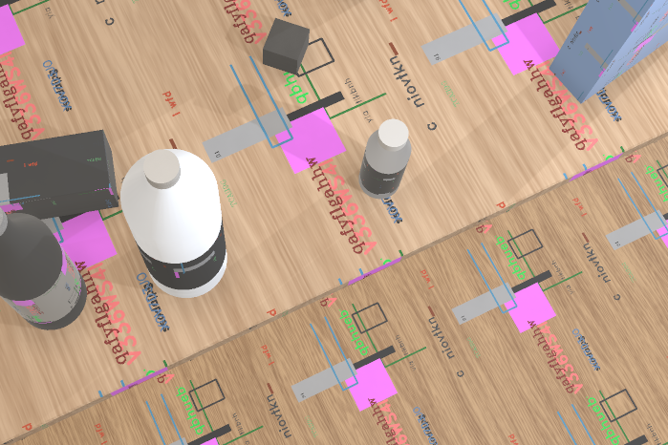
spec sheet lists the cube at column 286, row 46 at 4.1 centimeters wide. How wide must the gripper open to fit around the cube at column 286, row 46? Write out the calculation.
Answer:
Actual span = 4.1 cm (from the question)
So the width is 4.1 cm.
